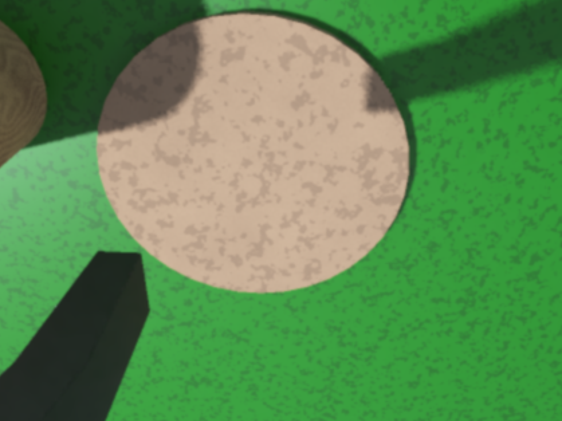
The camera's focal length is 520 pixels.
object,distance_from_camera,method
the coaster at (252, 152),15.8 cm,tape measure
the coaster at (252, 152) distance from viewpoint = 15.8 cm.
